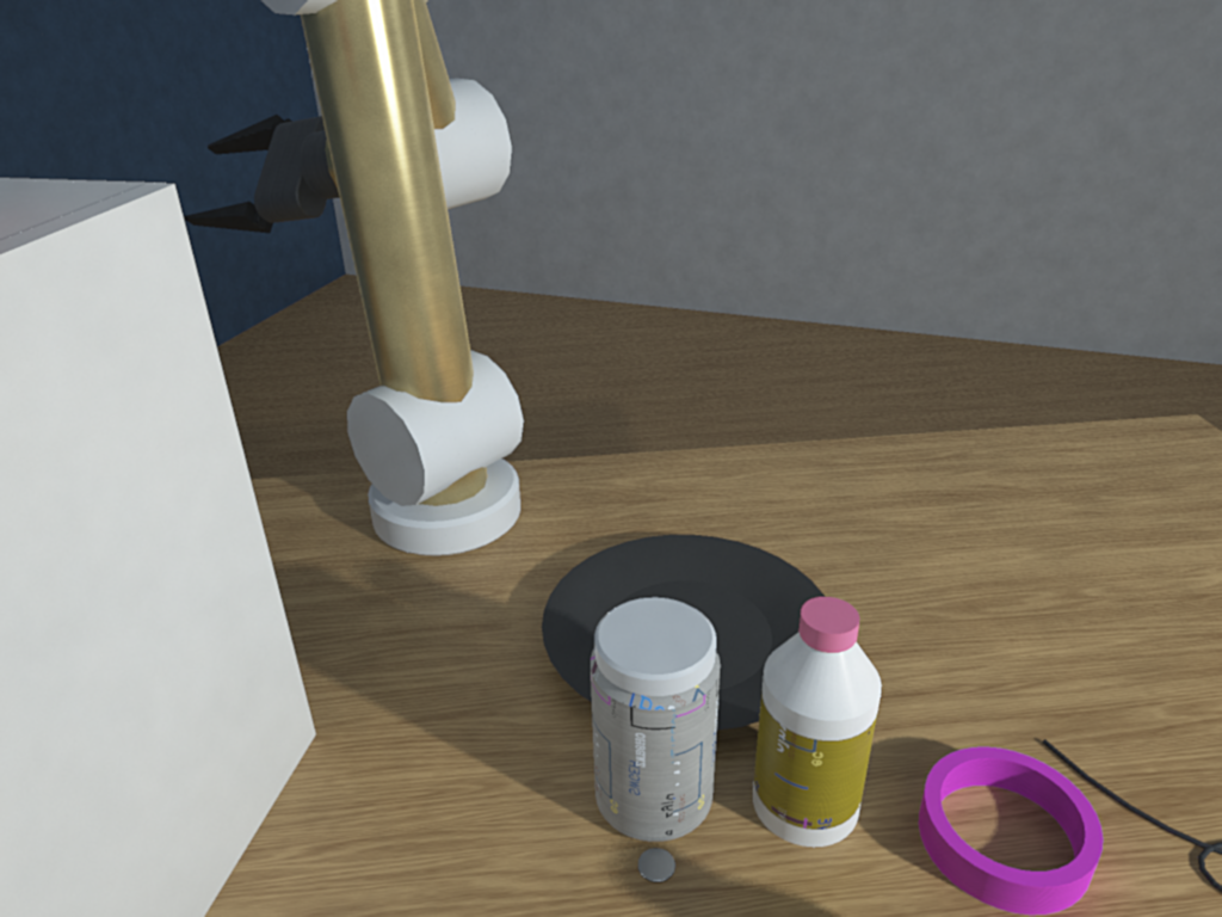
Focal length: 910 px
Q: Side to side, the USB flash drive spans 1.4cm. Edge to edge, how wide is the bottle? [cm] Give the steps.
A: Distance ≈ 49.1 cm
Edges: (760, 715), (874, 727)
Span in pixels = √((874 − 760)² + (727 − 715)²) = 115 px
Physical span = distance × span in pixels / focal length = 49.1 × 115 / 910 = 6.2 cm
